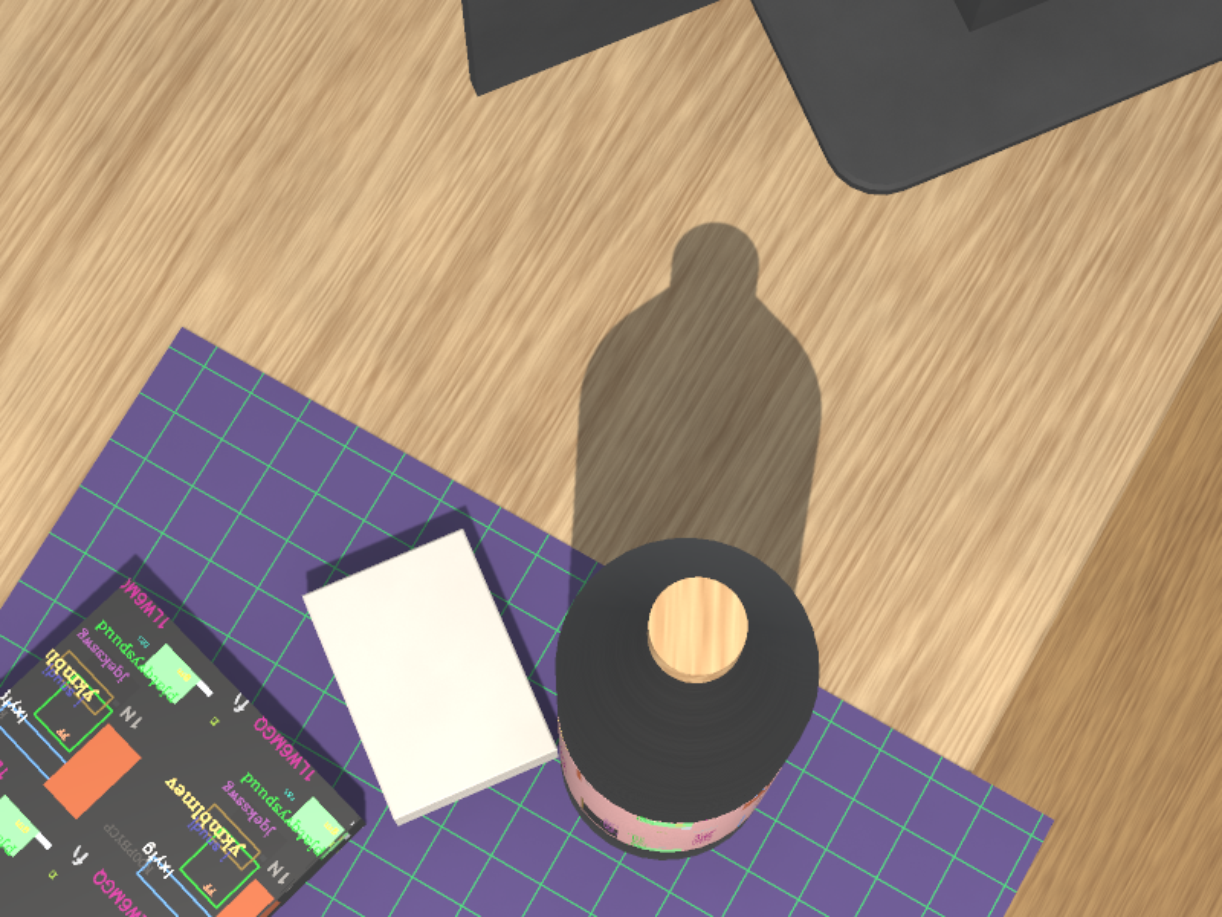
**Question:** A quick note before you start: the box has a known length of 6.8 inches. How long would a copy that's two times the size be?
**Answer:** 13.6 inches

